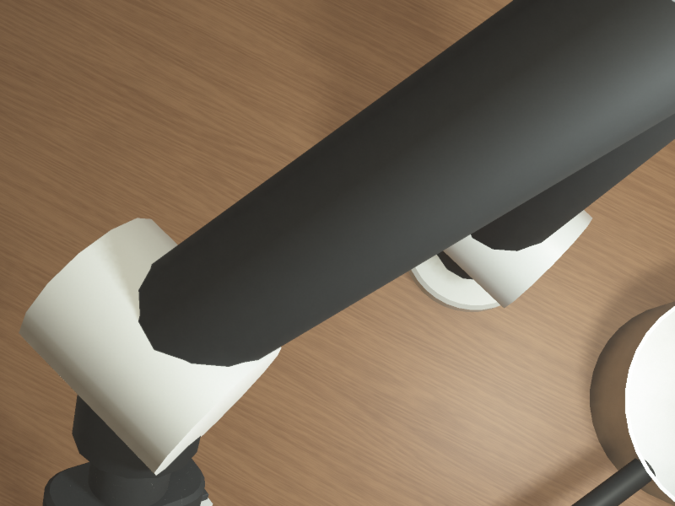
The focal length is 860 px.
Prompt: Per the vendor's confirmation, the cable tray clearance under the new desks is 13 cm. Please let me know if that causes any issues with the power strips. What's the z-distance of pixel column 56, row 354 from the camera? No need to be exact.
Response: 47 cm

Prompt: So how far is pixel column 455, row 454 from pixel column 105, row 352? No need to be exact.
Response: 46 cm

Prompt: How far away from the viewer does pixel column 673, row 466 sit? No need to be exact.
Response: 82 cm

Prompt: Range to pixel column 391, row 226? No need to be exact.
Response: 39 cm

